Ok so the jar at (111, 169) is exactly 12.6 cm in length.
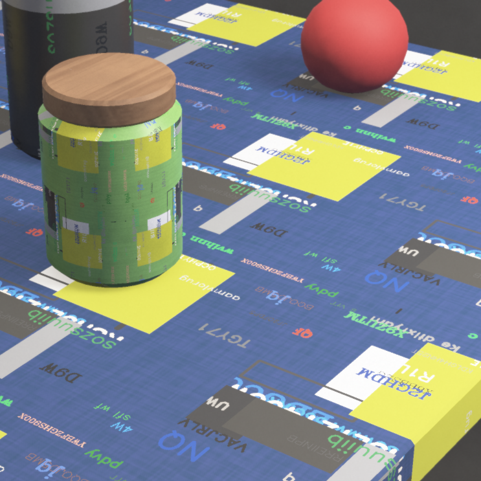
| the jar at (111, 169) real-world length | 12.6 cm. |
